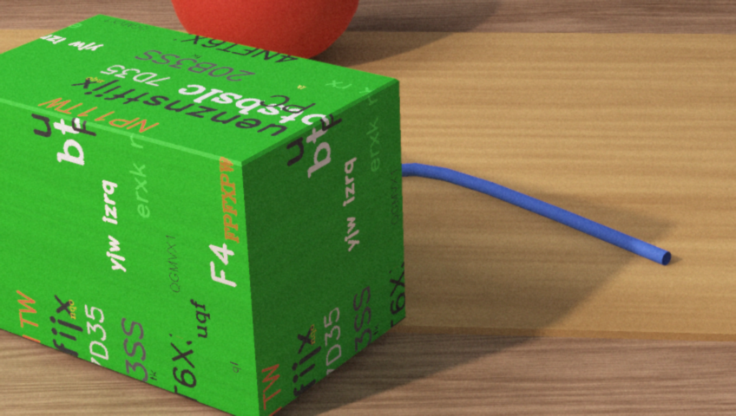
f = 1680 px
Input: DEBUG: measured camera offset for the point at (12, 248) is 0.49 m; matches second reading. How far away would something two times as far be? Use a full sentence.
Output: That would be 0.98 m.
